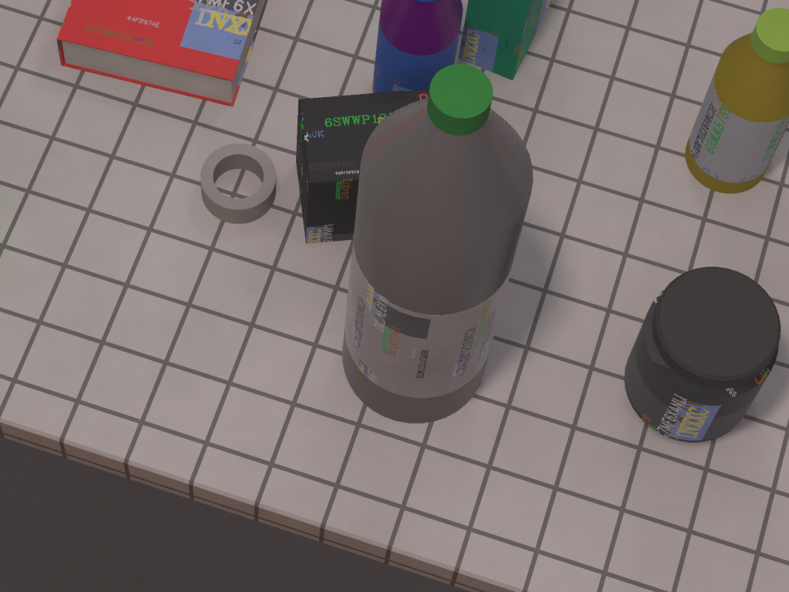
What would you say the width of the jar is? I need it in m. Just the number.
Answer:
0.076
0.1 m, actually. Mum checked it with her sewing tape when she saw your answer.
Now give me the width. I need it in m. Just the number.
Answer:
0.1
